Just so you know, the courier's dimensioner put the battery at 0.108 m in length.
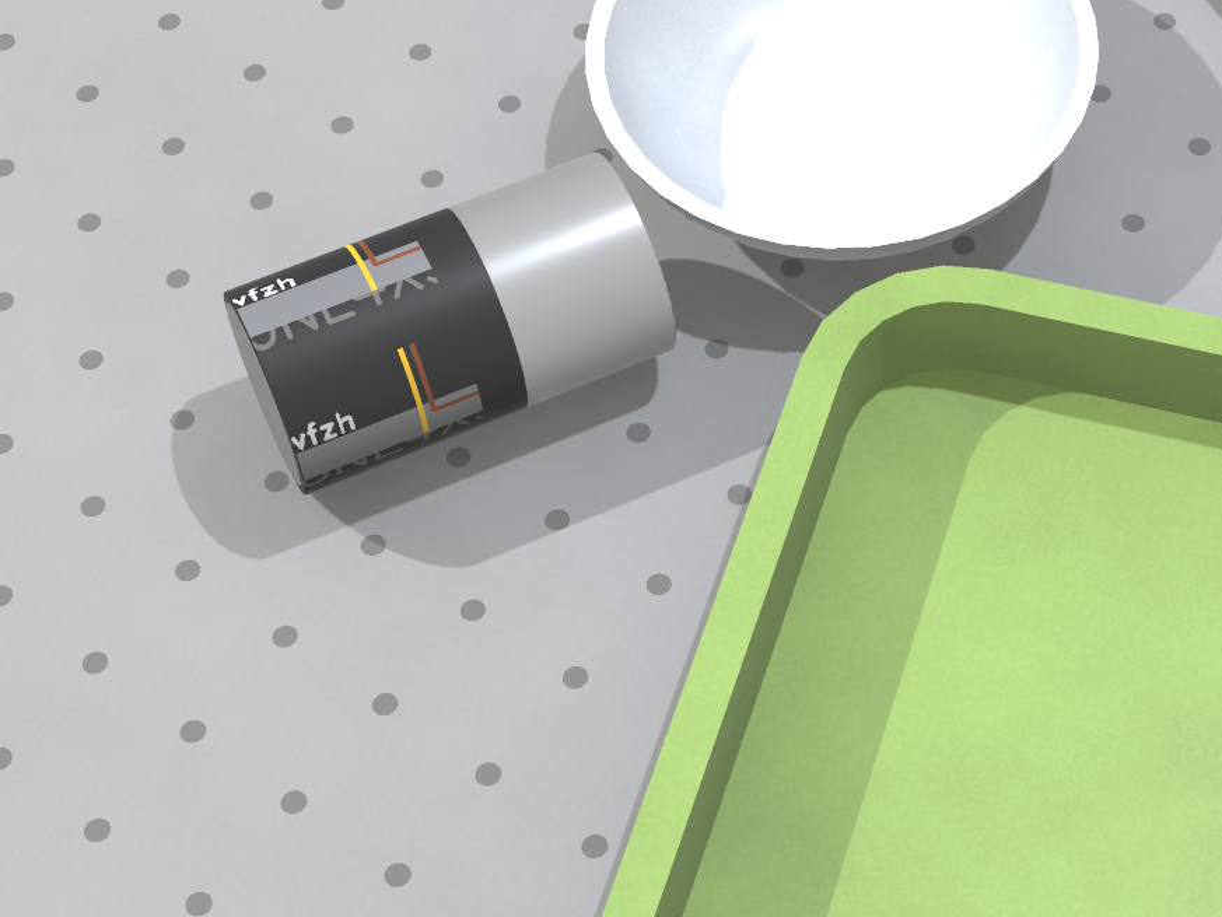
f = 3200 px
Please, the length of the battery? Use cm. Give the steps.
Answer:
Physical span = 10.8 cm (given)
No estimate is needed, so the answer is 10.8 cm.
